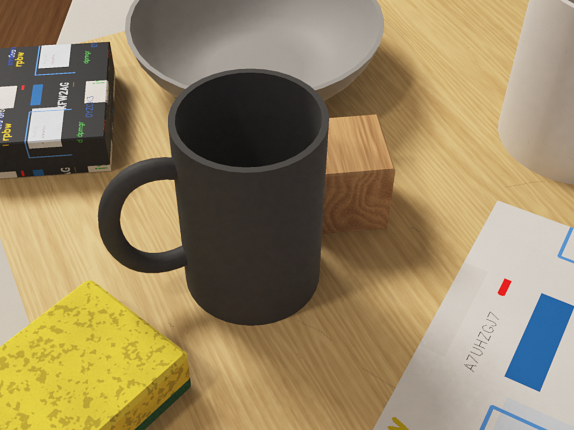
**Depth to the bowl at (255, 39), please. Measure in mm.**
roughly 565 mm

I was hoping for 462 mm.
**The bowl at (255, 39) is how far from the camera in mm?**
roughly 565 mm

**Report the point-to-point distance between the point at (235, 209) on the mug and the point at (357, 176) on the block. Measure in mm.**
roughly 92 mm

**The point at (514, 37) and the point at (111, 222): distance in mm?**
roughly 335 mm

